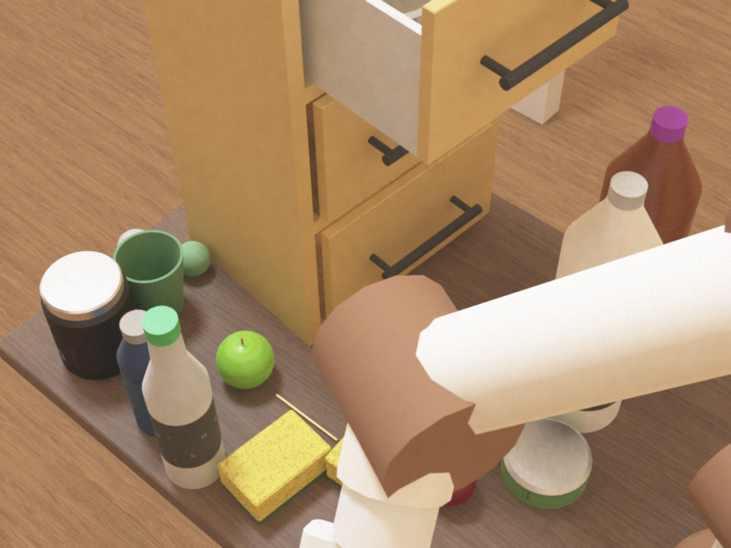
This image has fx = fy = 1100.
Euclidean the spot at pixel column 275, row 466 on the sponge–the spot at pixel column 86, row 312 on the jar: 9 inches
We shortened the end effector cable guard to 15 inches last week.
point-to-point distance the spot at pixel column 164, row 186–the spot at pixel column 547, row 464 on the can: 63 inches
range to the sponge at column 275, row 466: 41 inches
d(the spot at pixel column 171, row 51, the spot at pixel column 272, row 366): 13 inches
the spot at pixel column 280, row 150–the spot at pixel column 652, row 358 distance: 18 inches
